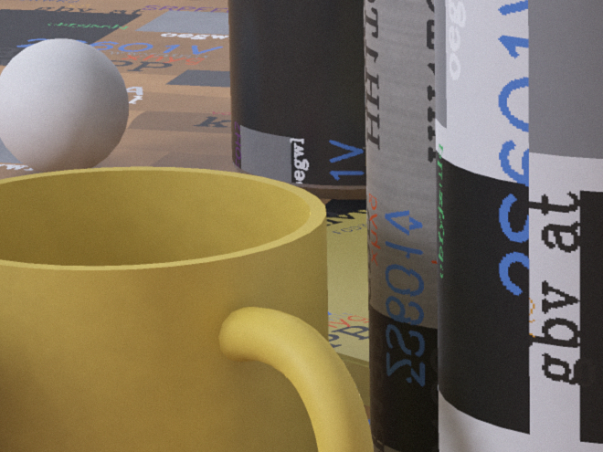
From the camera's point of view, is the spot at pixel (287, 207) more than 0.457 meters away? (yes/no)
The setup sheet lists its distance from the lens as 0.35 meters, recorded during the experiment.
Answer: No.
